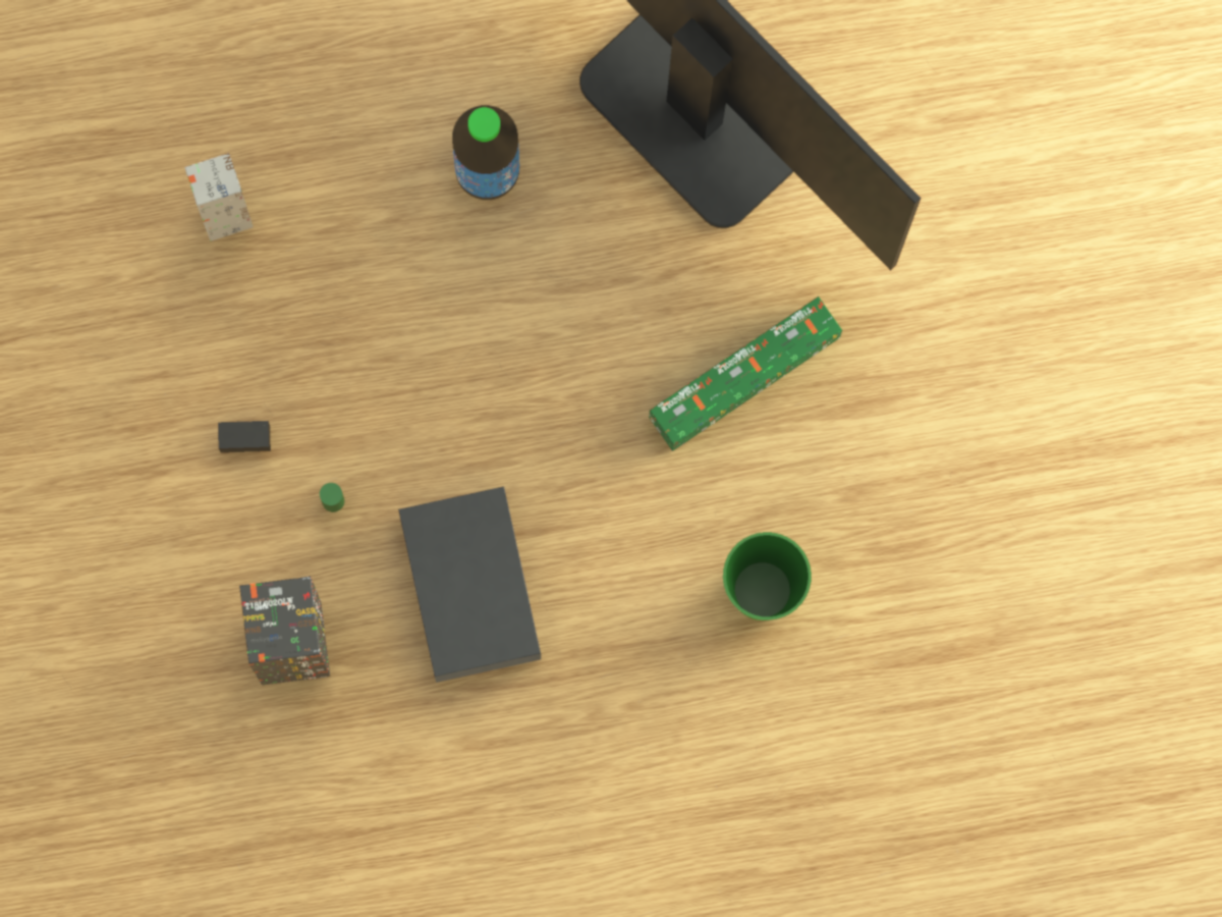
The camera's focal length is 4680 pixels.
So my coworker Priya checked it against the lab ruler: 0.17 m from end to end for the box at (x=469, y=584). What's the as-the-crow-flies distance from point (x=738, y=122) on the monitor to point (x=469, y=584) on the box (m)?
0.53
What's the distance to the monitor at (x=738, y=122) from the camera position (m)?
4.58
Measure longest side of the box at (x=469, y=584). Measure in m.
0.17
